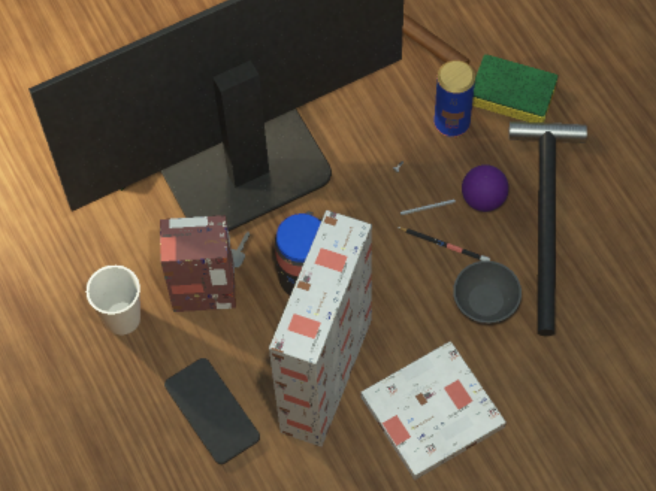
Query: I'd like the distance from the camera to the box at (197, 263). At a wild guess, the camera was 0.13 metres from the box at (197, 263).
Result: approximately 2.25 metres
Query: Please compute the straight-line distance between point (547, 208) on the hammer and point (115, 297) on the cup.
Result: approximately 0.62 metres
